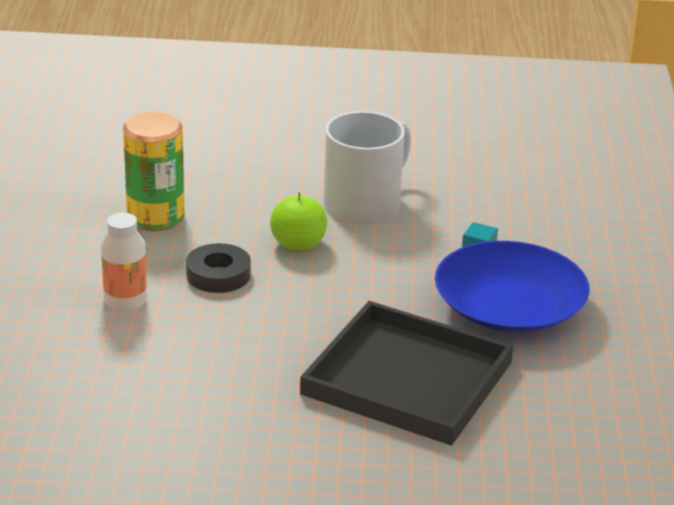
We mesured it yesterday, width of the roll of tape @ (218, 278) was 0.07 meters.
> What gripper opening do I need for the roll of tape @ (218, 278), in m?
0.07 meters.
